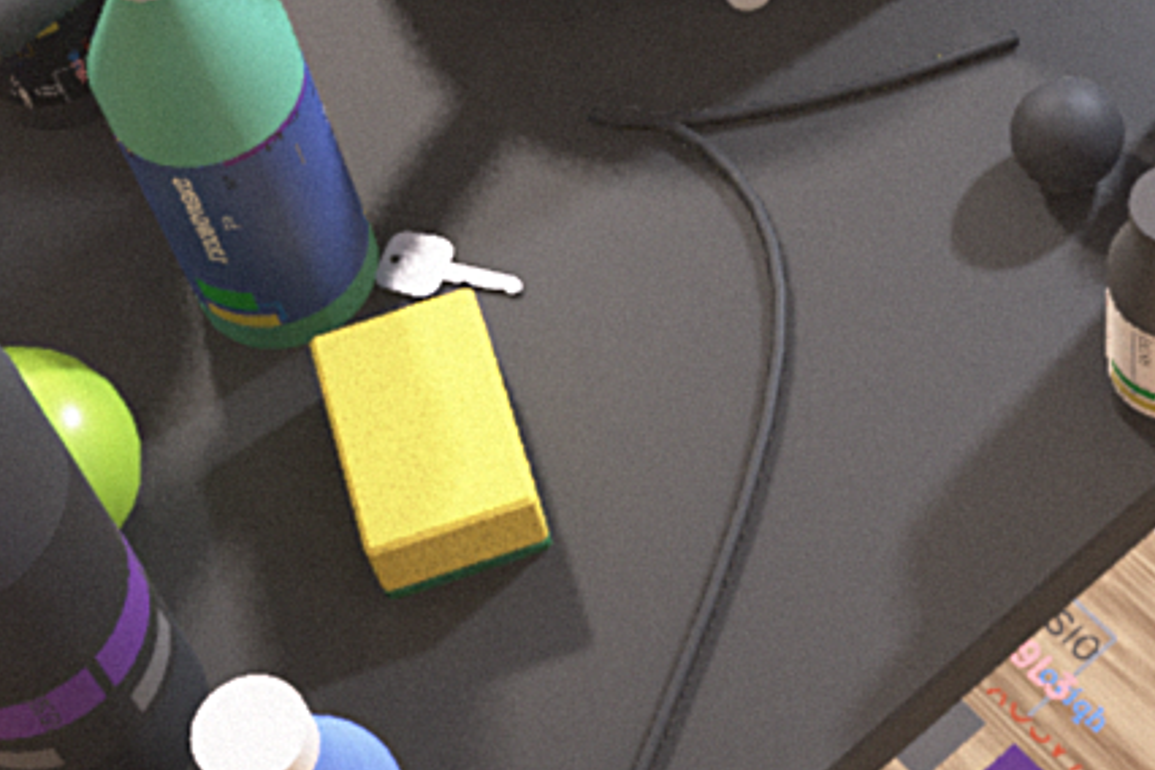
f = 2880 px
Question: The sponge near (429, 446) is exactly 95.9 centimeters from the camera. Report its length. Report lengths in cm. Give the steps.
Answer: Depth ≈ 95.9 cm (given)
Edge pixels: (387, 316), (467, 575)
Span in pixels = √((467 − 387)² + (575 − 316)²) = 271 px
Actual span = depth × span in pixels / focal length = 95.9 × 271 / 2880 = 9.0 cm
